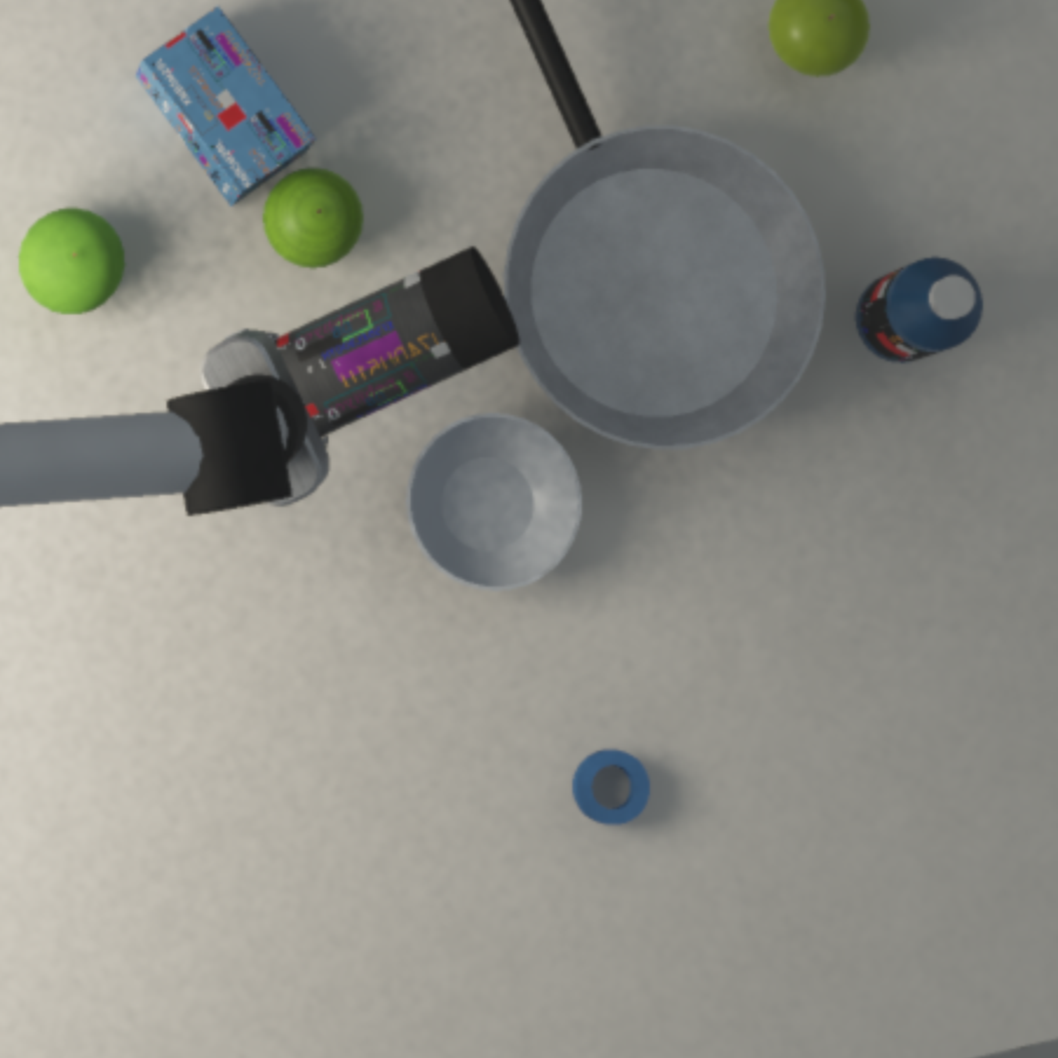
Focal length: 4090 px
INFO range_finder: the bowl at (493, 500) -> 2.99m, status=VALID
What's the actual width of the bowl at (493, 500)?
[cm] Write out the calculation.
Distance = 299.0 cm, as given
Edge pixels: (407, 502), (580, 502)
Span in the image = 580 - 407 = 173 px
Actual span = distance * span in the image / focal length = 299.0 * 173 / 4090 = 12.6 cm
